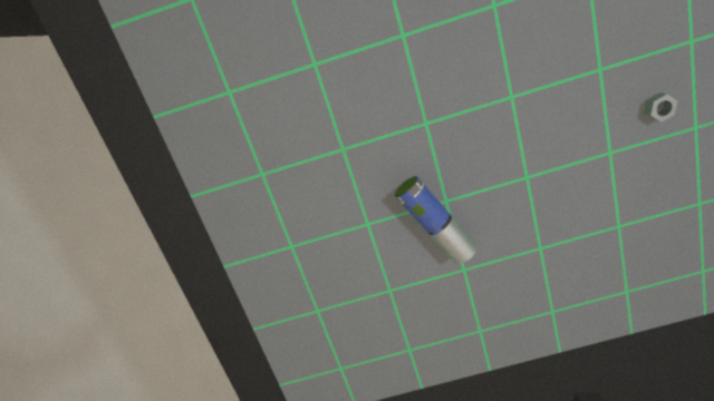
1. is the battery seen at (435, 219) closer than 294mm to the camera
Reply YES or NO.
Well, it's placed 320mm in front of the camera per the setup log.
NO
